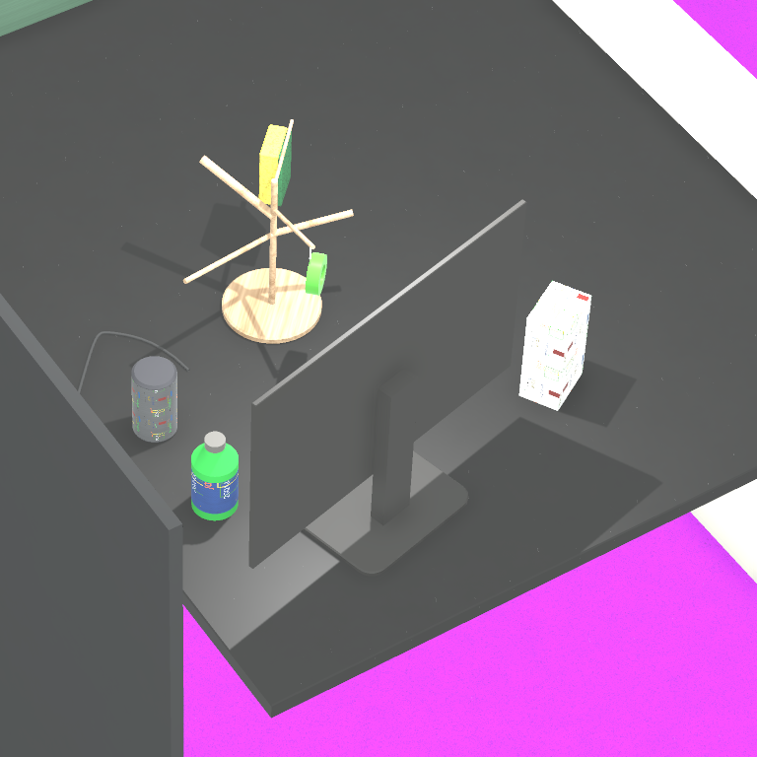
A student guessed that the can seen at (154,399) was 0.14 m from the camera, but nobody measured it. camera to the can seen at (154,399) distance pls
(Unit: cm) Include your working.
Physical size: about 13.2 cm
Edge pixels: (154, 356), (154, 442)
Size in pixels = 442 - 356 = 86 px
Focal length: about 3350 px
Depth = focal length * physical size / size in pixels = 3350 * 13.2 / 86 = 514.2 cm
